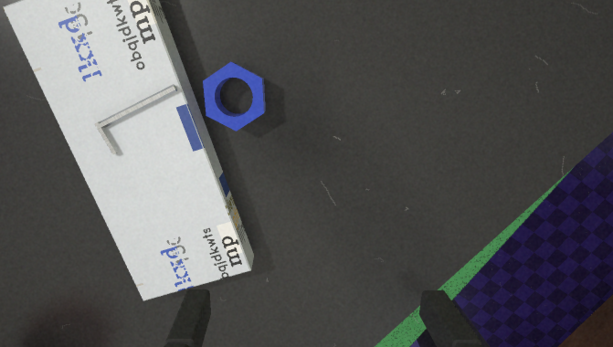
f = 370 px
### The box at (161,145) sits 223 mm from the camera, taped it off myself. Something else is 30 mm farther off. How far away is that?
253 mm

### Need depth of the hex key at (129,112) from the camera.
213 mm

